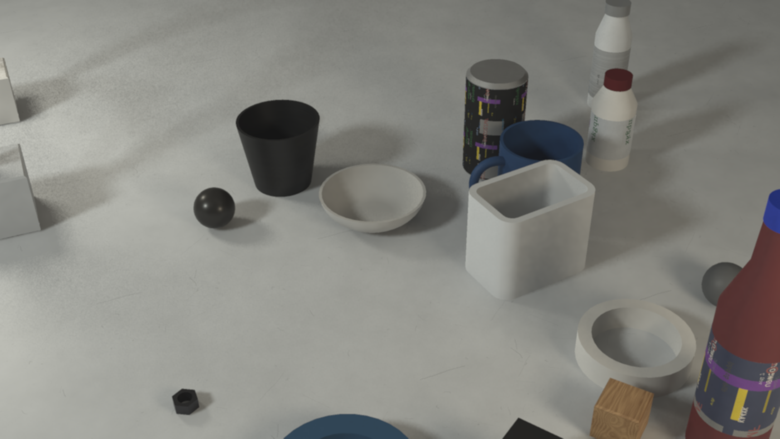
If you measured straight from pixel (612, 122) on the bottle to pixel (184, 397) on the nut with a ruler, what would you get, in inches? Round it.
21 inches
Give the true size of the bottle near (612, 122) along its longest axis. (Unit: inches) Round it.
5 inches
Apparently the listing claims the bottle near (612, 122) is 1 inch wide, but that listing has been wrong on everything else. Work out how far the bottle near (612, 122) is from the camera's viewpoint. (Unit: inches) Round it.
41 inches
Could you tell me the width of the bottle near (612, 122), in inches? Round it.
2 inches
